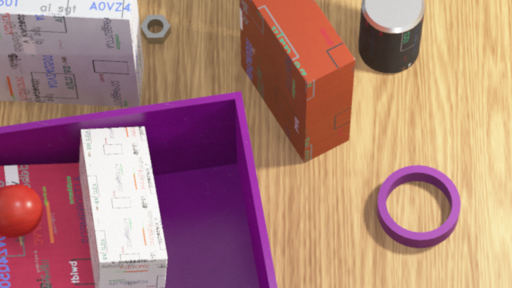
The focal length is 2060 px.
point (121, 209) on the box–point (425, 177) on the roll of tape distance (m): 0.4
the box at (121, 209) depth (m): 2.23
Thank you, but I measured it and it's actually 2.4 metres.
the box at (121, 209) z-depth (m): 2.4
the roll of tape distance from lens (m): 2.6
